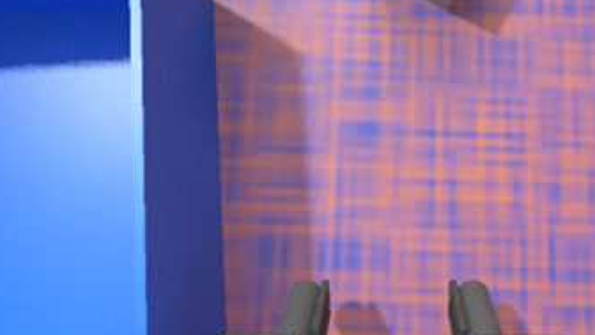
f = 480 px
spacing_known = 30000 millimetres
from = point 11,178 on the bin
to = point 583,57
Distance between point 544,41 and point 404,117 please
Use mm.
Around 67 millimetres.

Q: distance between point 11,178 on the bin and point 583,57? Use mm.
I think there's been a mix-up: it looks like 226 millimetres, not 30000 millimetres.

